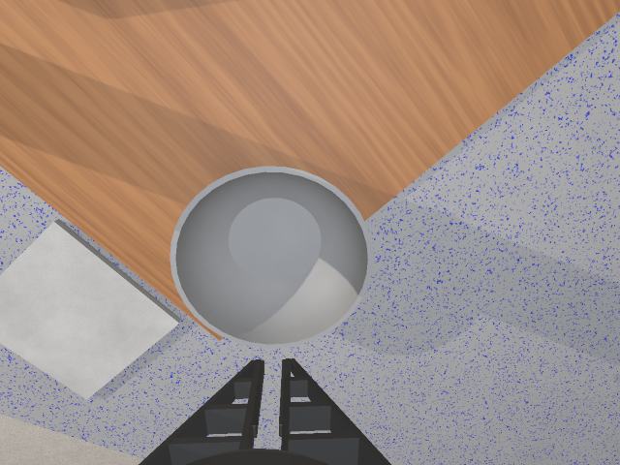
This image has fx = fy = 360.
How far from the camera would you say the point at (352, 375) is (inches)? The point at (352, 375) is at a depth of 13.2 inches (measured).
13.2 inches

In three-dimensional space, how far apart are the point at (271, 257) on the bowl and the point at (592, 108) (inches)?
10.1 inches

